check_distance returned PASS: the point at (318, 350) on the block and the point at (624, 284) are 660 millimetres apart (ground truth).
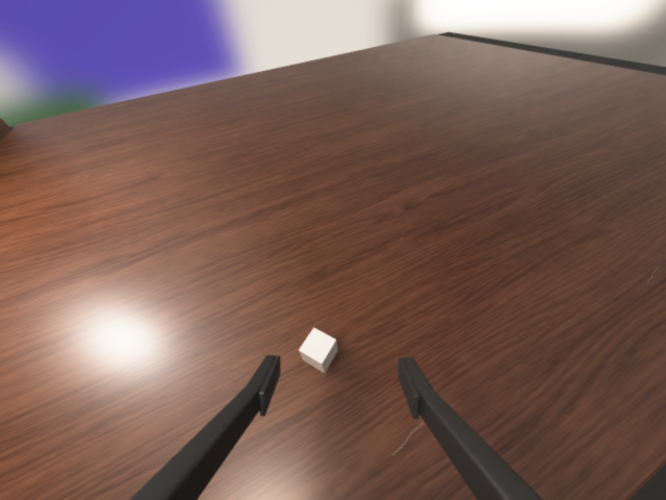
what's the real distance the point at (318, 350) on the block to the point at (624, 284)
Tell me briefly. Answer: I get 660 millimetres.
